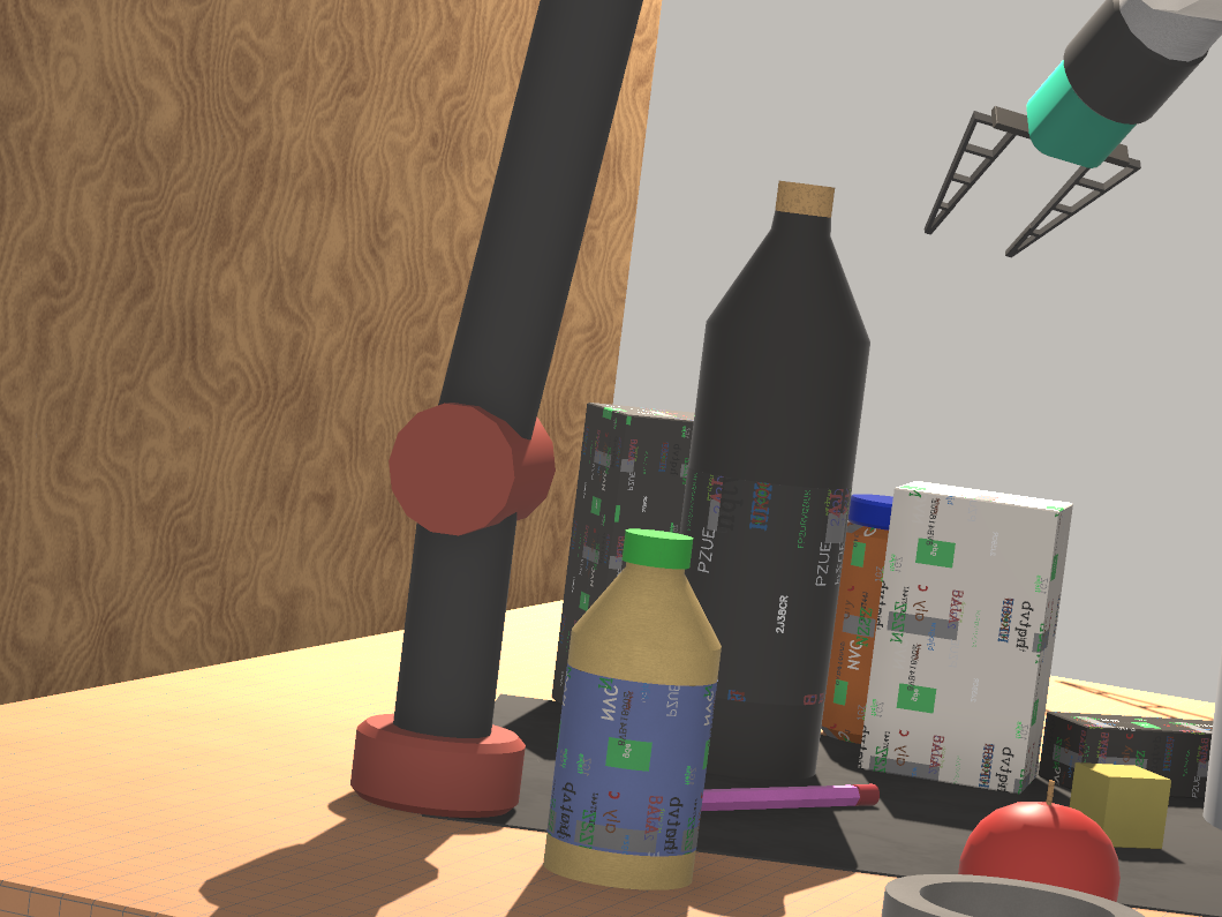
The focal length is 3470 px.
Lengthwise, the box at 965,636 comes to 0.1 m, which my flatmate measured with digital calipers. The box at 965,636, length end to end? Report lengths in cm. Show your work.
Real size ≈ 10.0 cm (your figure)
No estimate is needed, so the answer is 10.0 cm.
